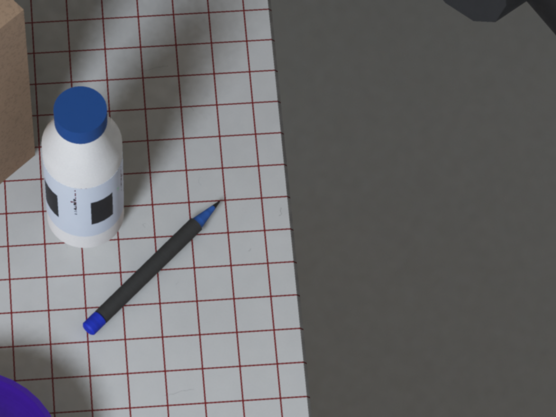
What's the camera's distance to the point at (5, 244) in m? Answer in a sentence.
I'd estimate 1.79 metres.
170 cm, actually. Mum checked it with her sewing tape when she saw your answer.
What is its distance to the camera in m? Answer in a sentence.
The camera is 1.7 metres from the point at (5, 244).
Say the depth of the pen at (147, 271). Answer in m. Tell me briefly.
1.69 metres from the camera.
